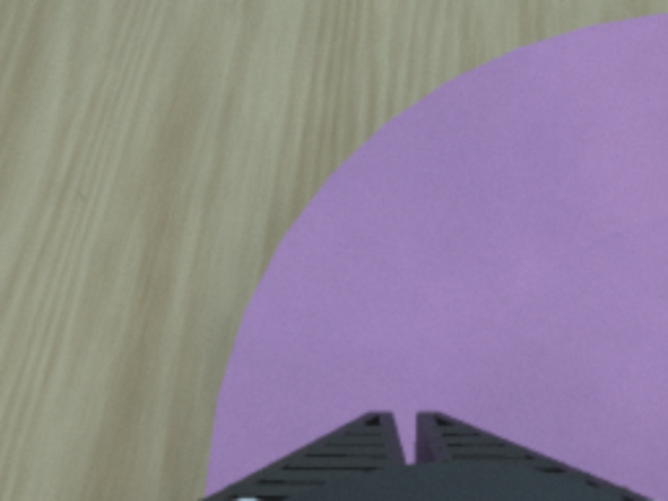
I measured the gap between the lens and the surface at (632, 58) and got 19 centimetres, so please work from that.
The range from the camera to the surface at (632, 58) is 19 centimetres.
